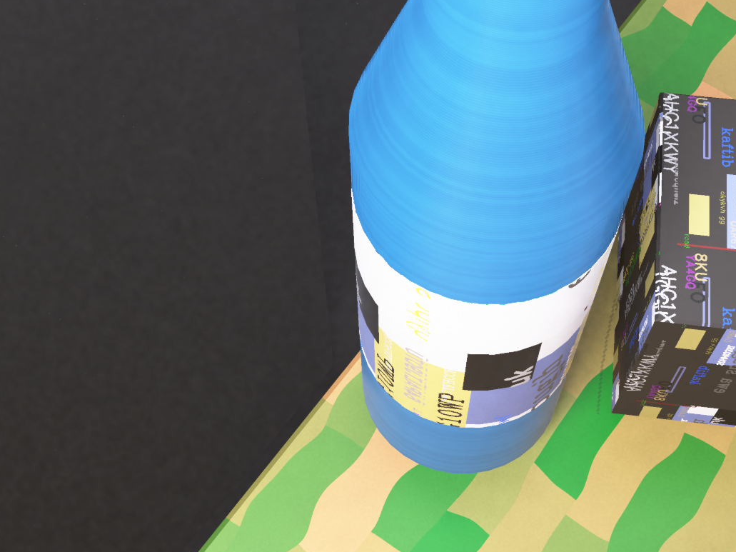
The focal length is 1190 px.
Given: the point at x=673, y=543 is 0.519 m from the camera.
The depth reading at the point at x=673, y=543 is 0.519 m.
